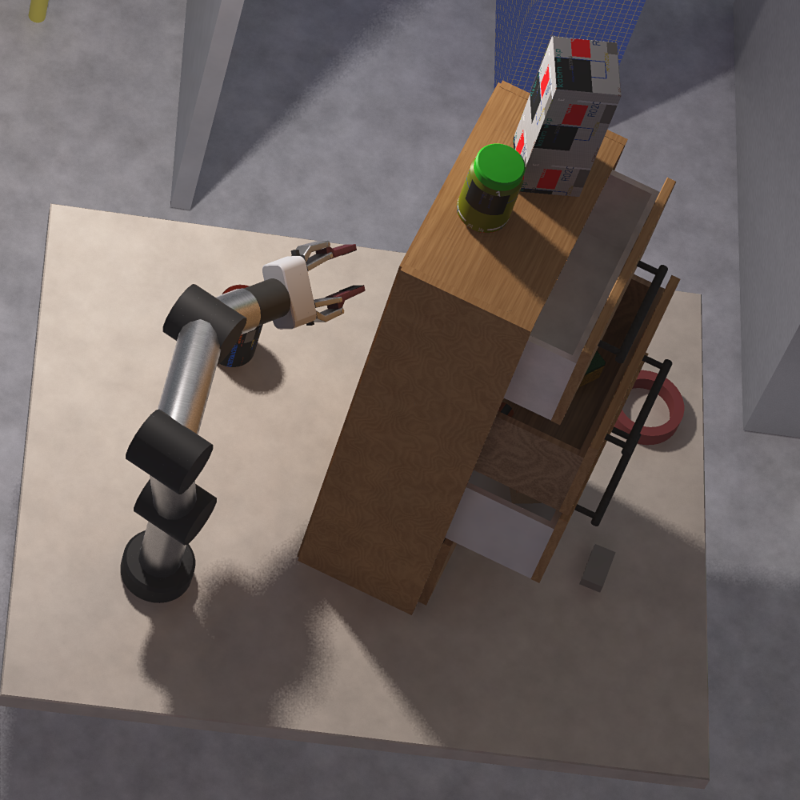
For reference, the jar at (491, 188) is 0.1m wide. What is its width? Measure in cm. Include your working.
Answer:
True size ≈ 10.0 cm (your figure)
So the width is 10.0 cm.
